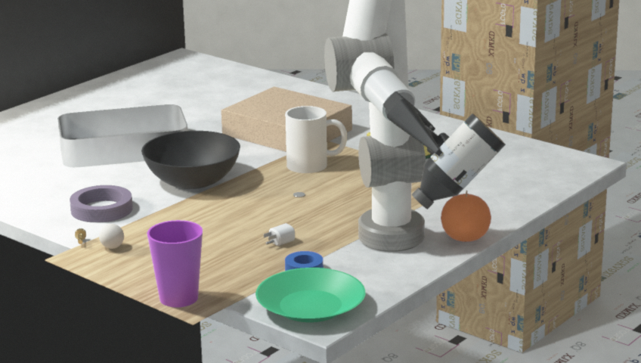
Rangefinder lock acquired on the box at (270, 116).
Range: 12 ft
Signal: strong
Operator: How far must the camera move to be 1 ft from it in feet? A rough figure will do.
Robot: 11 ft
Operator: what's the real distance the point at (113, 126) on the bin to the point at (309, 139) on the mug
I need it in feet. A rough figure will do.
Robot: 2 ft
